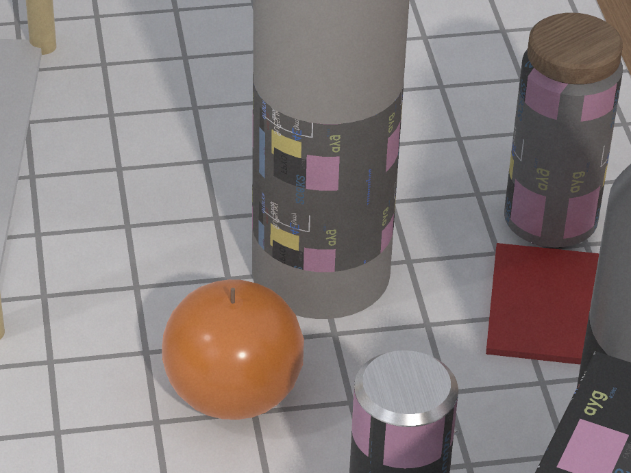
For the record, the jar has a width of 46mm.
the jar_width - 46mm
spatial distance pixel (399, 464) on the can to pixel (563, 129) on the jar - 224mm
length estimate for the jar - 118mm
